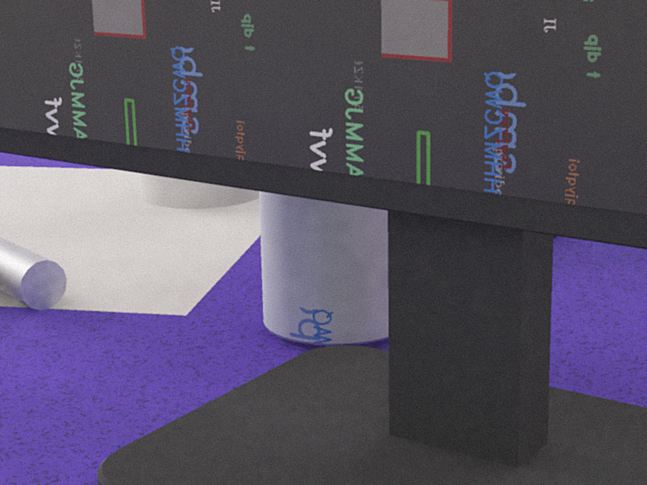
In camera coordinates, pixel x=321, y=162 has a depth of 48.9 centimeters.
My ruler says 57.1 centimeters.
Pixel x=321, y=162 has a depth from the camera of 57.1 centimeters.
